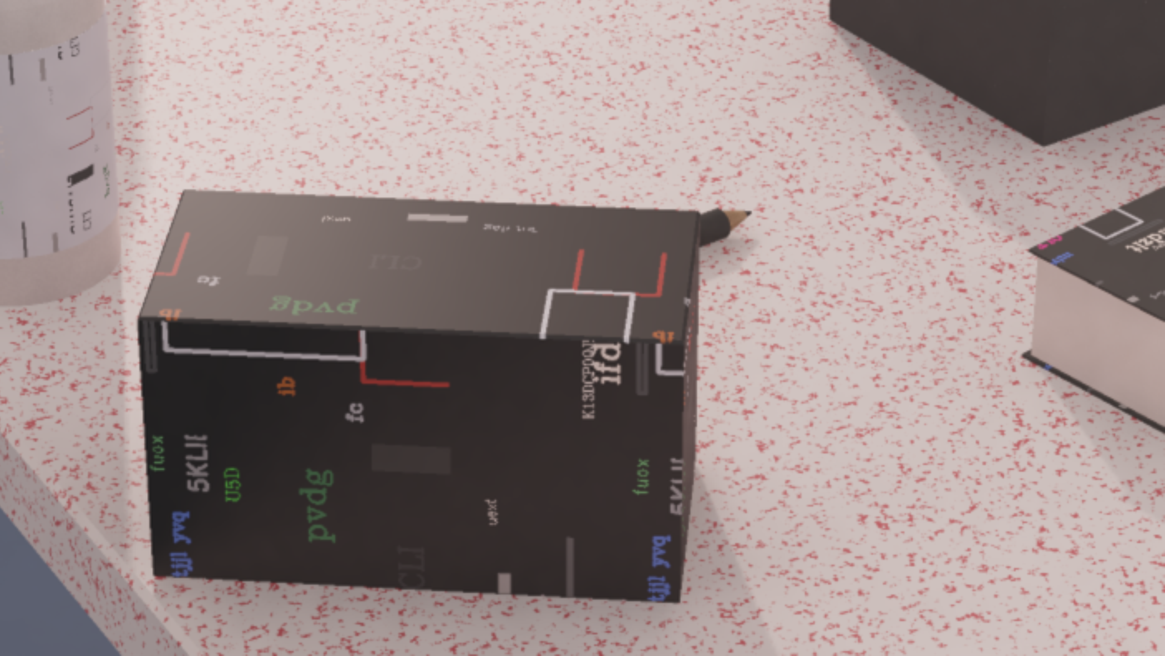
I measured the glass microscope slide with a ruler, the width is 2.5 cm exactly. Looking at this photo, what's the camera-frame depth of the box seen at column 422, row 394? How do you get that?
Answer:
Actual span ≈ 13.2 cm
Opposite edges: (142, 384), (696, 407)
Span in the image = √((696 - 142)² + (407 - 384)²) = 554 px
Focal length ≈ 3990 px
Depth = focal length × actual span / span in the image = 3990 × 13.2 / 554 = 95.1 cm
